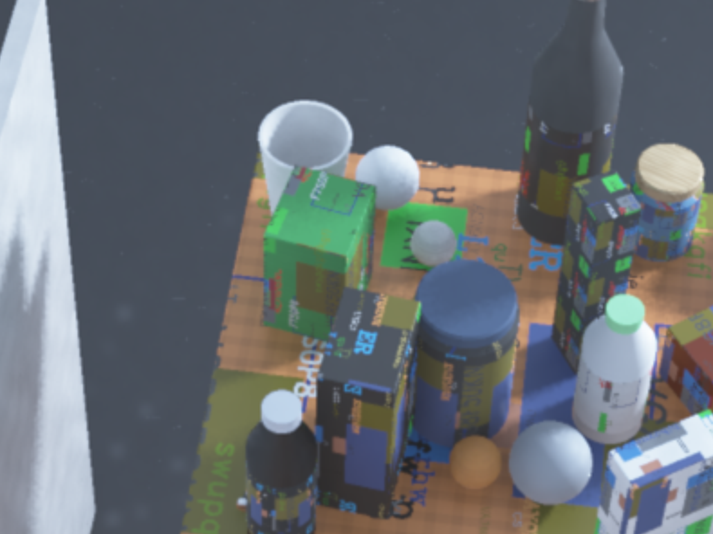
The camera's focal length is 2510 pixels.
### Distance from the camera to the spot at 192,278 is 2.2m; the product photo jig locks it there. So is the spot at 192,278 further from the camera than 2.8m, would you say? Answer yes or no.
no

